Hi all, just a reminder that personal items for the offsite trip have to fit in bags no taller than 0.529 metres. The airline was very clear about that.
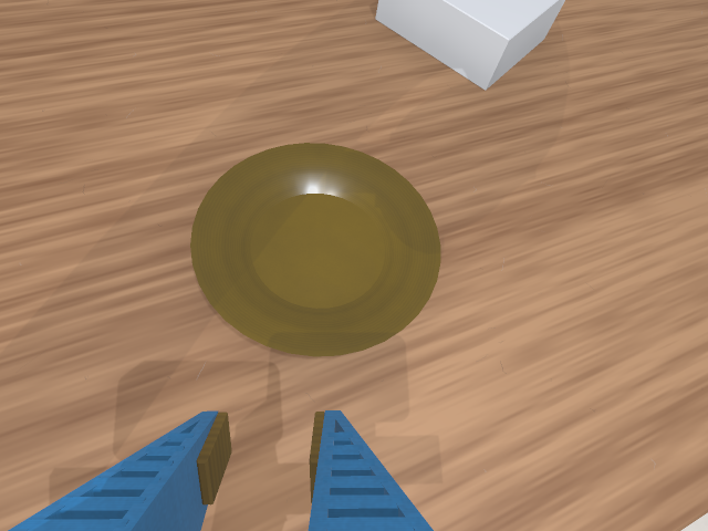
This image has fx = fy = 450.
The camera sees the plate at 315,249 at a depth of 0.283 metres.
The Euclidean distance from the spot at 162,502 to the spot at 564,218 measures 0.328 metres.
